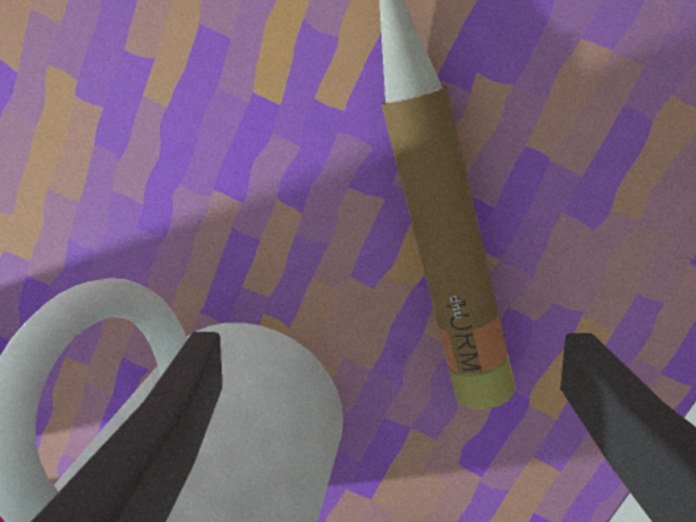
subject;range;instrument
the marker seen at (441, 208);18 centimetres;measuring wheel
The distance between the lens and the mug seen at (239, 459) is 16 centimetres.
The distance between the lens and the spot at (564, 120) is 19 centimetres.
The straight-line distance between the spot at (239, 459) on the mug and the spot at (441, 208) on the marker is 8 centimetres.
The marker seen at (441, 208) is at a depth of 18 centimetres.
